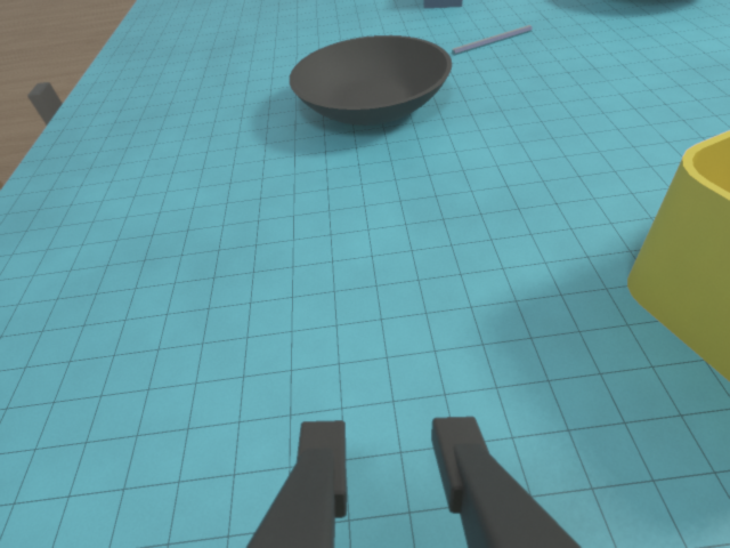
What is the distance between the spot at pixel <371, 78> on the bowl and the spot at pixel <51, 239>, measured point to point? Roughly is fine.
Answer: 0.22 metres
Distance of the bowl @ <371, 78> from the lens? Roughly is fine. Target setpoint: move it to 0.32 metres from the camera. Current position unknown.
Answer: 0.33 metres
